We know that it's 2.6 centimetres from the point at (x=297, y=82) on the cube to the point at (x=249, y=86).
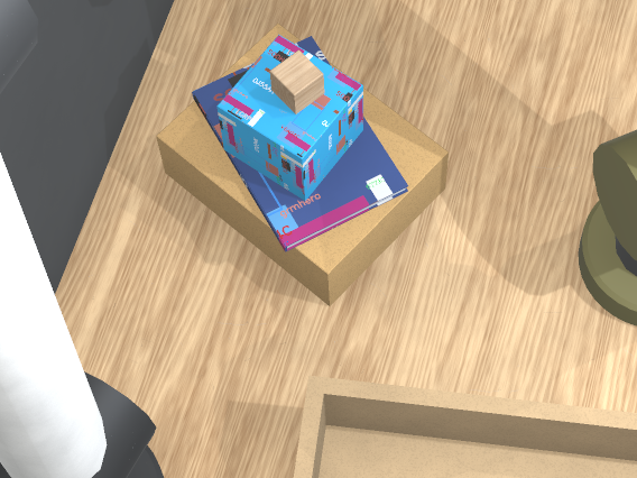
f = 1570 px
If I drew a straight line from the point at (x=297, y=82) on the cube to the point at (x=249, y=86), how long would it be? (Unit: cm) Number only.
2.6

